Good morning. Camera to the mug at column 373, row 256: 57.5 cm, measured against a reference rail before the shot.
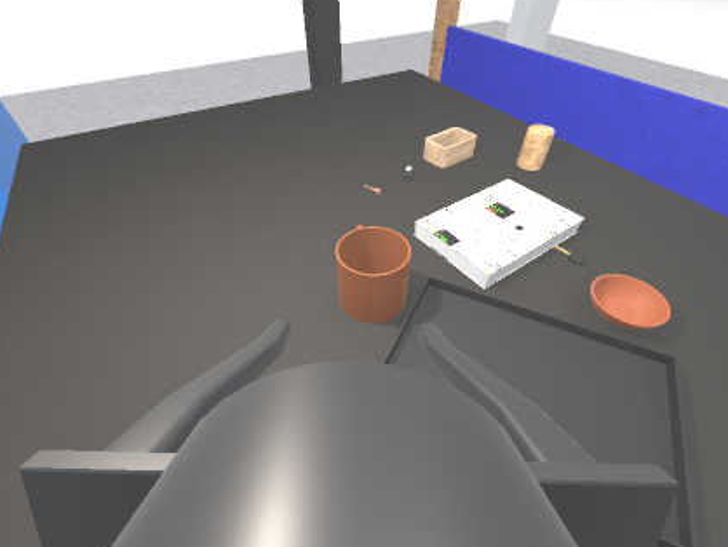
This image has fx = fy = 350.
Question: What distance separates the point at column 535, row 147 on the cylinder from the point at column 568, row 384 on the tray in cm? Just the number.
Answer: 57.2

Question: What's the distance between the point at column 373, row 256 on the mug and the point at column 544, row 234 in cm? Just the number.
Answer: 30.8

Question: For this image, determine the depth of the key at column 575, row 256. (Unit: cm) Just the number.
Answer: 63.2

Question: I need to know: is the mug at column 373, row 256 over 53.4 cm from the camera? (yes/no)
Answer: yes

